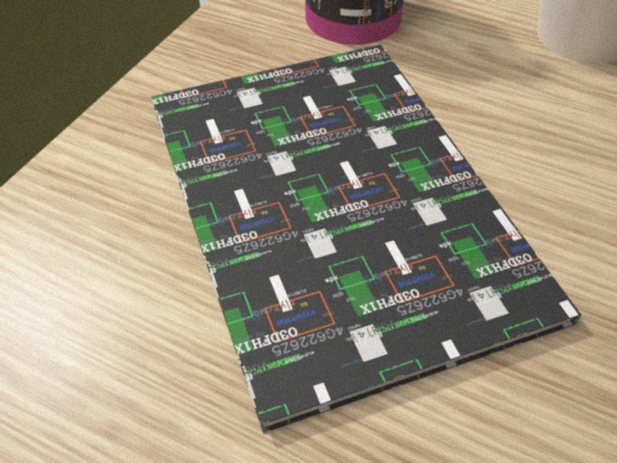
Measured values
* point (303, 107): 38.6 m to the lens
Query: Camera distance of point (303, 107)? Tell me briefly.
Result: That 38.6 m doesn't fit this picture. I'd estimate 38.6 centimetres.
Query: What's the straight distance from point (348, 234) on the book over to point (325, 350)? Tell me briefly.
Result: It's about 6.5 centimetres.
